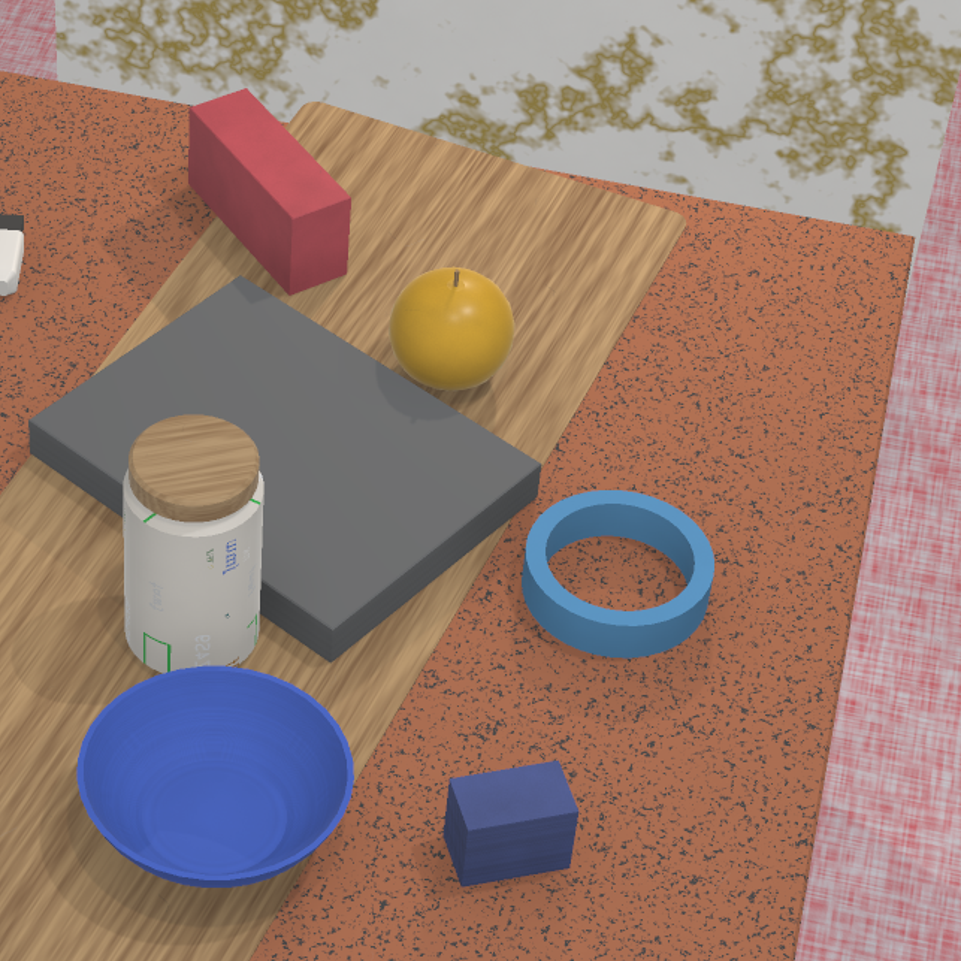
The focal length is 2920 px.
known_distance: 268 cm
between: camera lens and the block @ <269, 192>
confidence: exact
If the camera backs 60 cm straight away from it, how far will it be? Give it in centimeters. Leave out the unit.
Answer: 328
